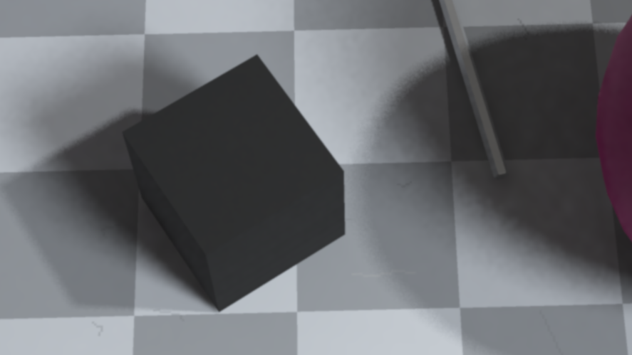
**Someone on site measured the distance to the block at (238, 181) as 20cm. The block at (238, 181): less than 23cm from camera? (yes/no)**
yes

